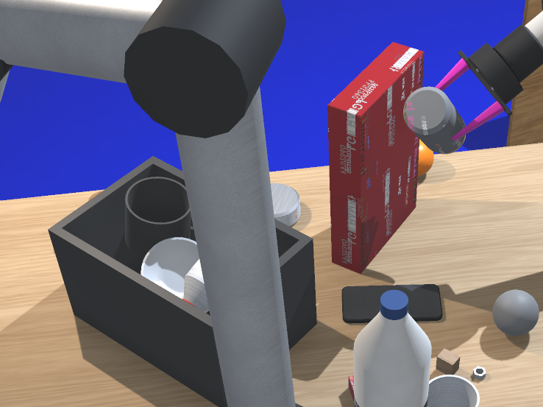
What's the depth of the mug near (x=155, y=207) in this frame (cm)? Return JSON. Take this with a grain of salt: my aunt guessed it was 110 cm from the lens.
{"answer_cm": 141.9}
